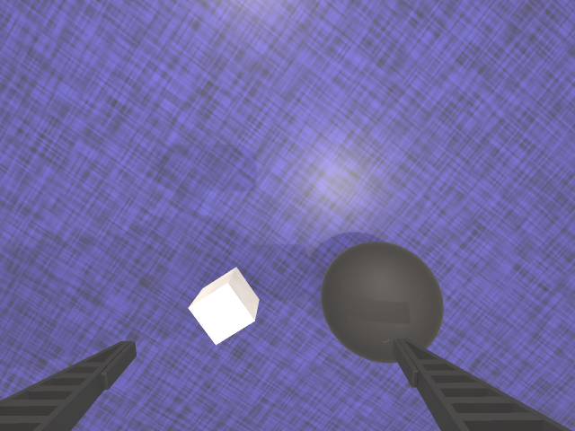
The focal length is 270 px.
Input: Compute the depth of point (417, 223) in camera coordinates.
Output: 184 mm
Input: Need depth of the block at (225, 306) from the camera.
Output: 160 mm
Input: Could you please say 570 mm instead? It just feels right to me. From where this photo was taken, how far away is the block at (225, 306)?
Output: 160 mm
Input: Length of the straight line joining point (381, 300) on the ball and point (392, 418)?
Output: 147 mm
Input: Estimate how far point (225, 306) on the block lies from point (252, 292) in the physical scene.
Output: 30 mm
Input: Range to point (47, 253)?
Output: 183 mm
